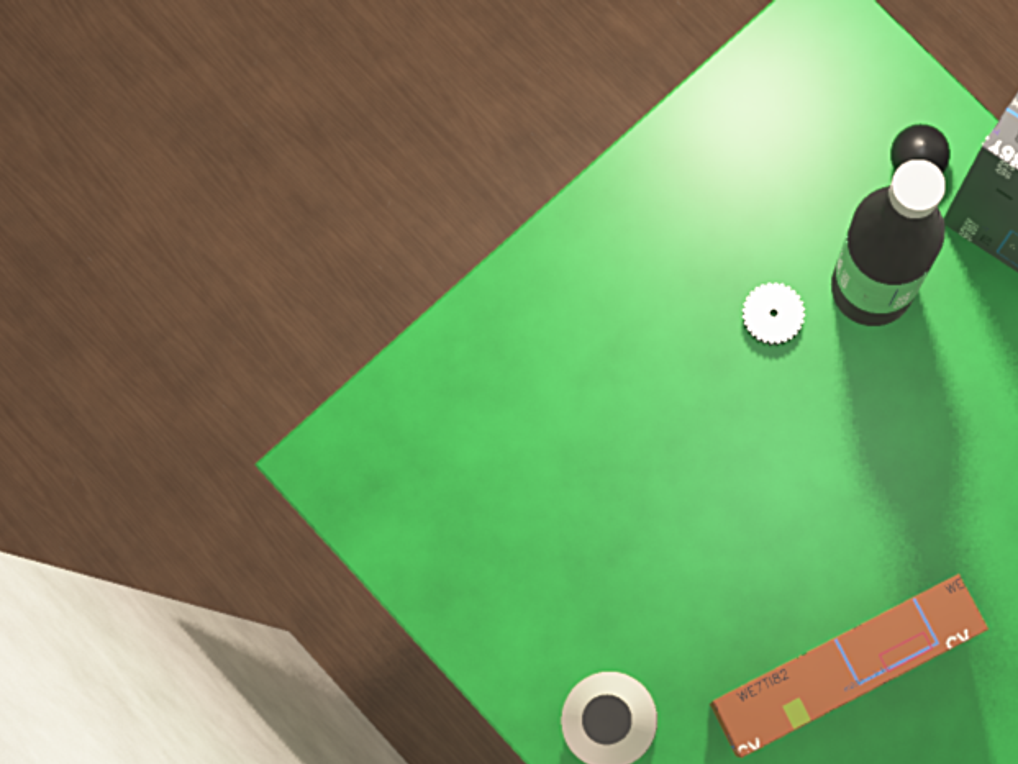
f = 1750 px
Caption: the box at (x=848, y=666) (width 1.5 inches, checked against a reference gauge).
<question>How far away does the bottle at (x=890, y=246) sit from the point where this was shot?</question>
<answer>Depth: 41.9 inches.</answer>
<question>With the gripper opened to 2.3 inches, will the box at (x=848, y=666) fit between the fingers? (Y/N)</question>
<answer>Y</answer>
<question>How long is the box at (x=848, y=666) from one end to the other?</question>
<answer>It's 6.9 inches long.</answer>
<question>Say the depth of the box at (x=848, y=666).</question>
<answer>Depth: 42.8 inches.</answer>
